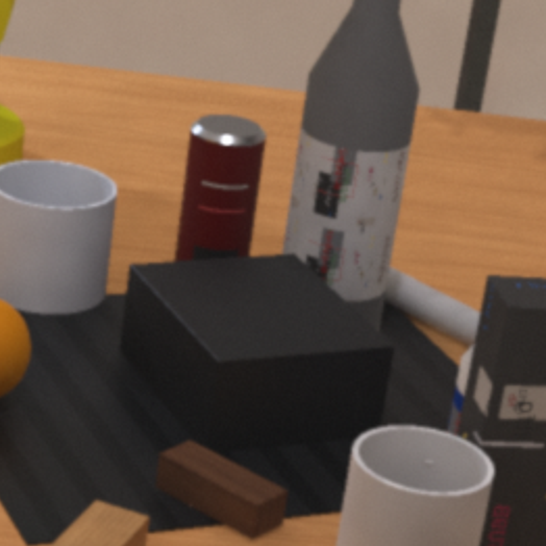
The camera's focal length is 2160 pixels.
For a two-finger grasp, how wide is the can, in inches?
2.1 inches or so.

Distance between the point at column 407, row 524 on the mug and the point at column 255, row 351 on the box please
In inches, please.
Roughly 10 inches.

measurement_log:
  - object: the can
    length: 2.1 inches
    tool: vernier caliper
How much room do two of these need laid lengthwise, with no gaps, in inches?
That comes to 4.2 inches.

